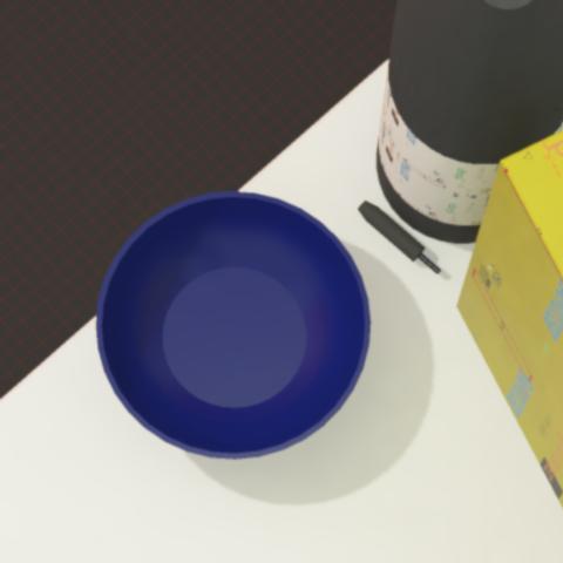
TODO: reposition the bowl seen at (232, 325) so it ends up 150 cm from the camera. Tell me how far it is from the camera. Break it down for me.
Real span ≈ 13.5 cm
Opposite edges: (137, 421), (328, 229)
Span in pixels = √((328 - 137)² + (421 - 229)²) = 271 px
Focal length ≈ 2800 px
Distance = focal length · real span / span in pixels = 2800 · 13.5 / 271 = 139.5 cm
